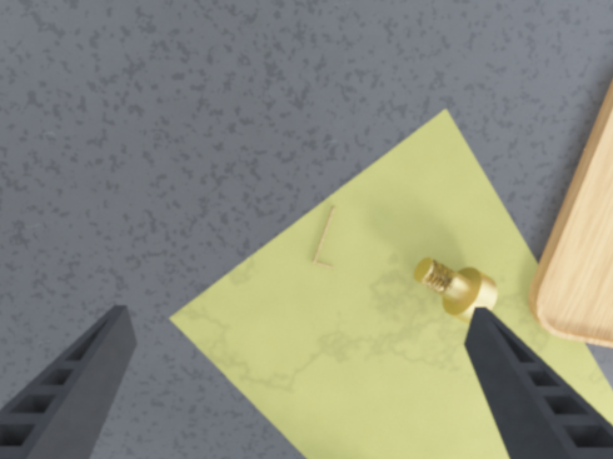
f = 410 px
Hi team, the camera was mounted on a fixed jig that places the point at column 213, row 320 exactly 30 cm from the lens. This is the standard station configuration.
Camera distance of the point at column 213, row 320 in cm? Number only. 30
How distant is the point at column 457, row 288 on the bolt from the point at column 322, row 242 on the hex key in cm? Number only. 10
